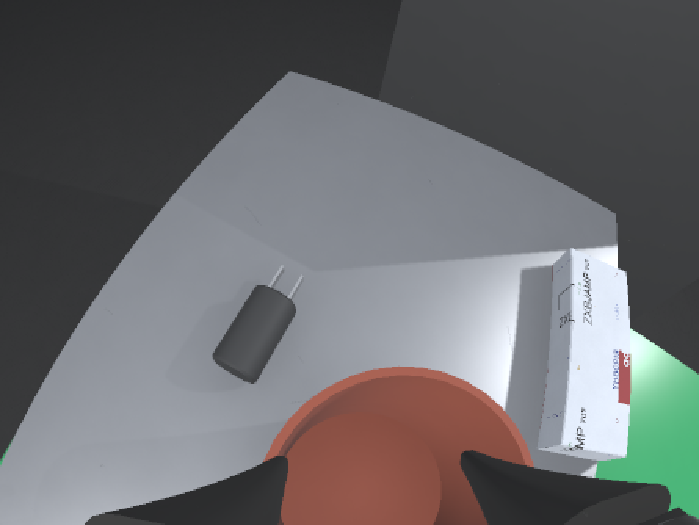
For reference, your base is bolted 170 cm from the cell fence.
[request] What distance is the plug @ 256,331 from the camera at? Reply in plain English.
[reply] Its depth is about 19 cm.
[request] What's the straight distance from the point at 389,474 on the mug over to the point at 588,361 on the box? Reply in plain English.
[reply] I'd say 13.6 cm.
